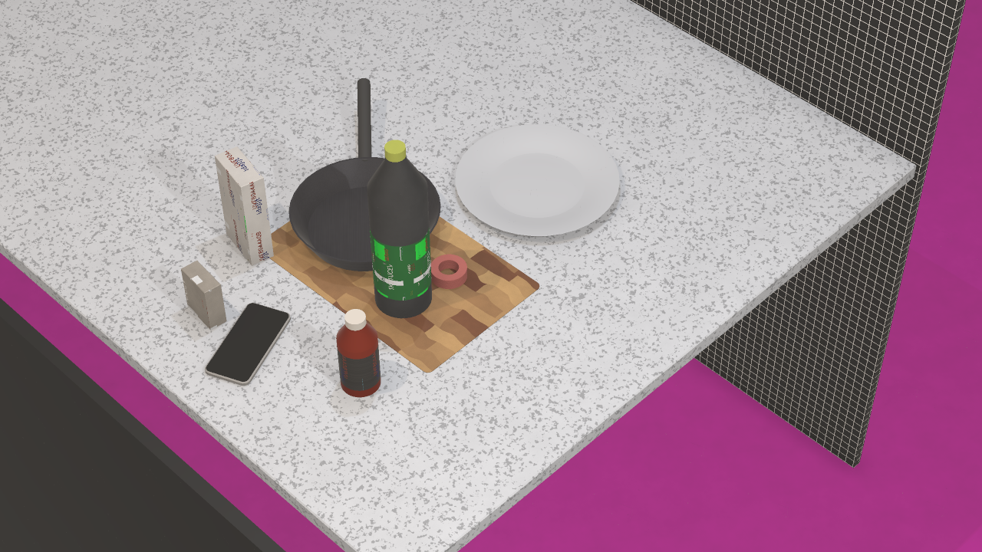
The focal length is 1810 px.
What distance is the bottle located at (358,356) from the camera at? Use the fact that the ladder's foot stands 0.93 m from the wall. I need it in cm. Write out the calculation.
Real size ≈ 5.8 cm
Endpoints: (338, 354), (378, 351)
Apparent size = sqrt((378 - 338)^2 + (354 - 351)^2) = 40 px
Depth = focal length * real size / apparent size = 1810 * 5.8 / 40 = 262.4 cm
